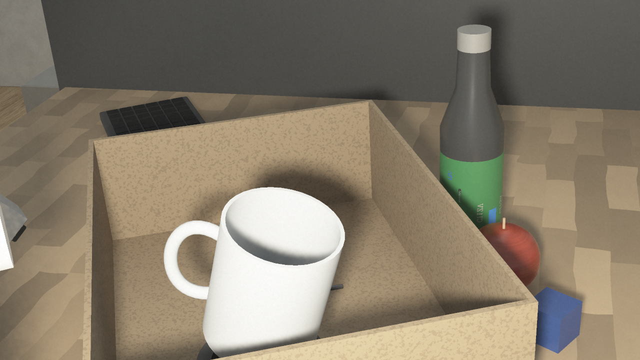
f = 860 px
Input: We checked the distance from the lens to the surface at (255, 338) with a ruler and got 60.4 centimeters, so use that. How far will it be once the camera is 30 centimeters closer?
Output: 30.4 centimeters
